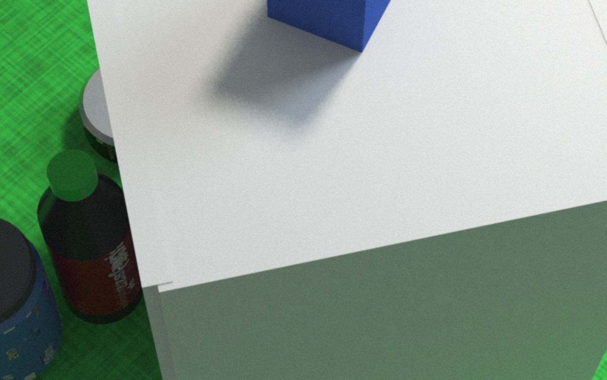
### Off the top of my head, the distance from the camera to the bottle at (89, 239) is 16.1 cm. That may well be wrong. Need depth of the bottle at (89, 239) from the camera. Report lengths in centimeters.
87.6

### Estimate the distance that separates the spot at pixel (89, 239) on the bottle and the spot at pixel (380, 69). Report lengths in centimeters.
30.8

